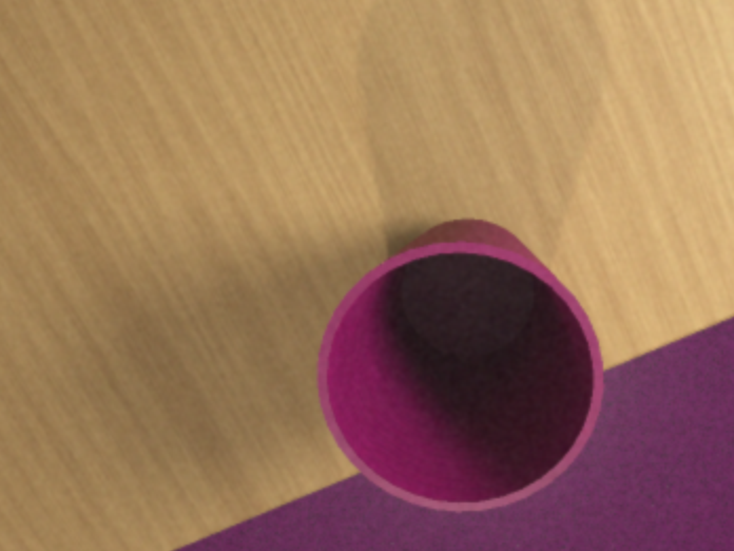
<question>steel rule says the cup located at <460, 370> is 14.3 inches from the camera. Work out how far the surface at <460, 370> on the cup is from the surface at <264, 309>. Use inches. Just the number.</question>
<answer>3.4</answer>
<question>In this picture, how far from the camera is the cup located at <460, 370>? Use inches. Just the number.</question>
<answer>14.3</answer>
